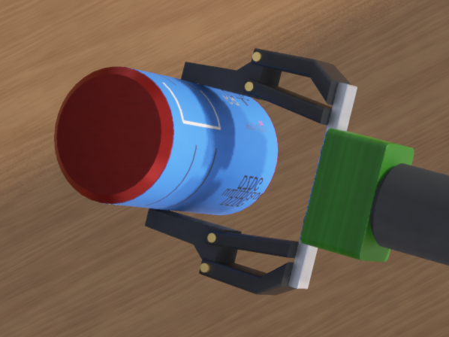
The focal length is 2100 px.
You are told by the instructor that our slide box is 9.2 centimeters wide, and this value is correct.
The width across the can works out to 6.4 centimeters.
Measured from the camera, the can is 99.3 centimeters away.
